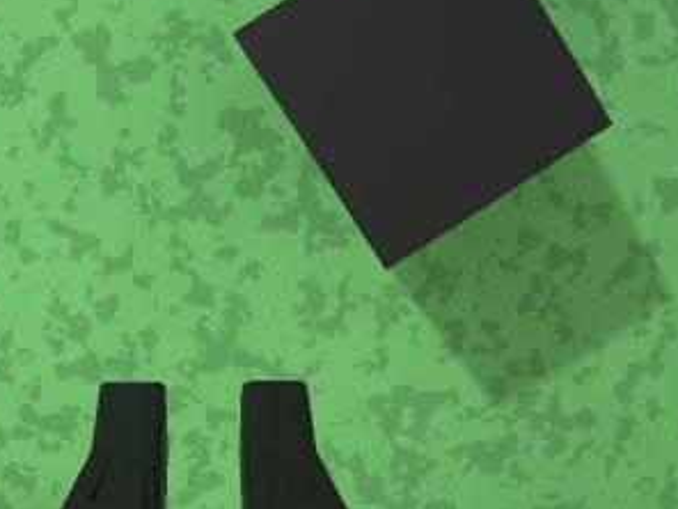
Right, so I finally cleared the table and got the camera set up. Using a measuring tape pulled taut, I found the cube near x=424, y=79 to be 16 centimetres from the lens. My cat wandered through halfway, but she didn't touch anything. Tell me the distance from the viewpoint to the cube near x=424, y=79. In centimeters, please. 16
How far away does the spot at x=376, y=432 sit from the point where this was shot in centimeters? 22.3
